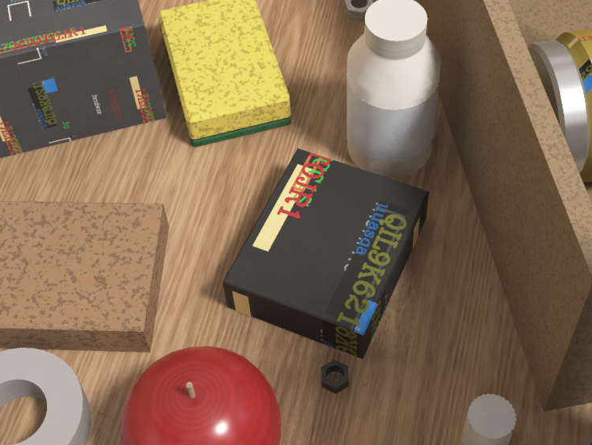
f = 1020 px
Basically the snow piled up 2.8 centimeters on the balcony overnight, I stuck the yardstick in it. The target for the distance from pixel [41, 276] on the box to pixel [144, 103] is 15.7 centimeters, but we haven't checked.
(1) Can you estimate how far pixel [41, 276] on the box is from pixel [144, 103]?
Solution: Approximately 12.2 centimeters.
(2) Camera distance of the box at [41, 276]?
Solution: About 50.3 centimeters.
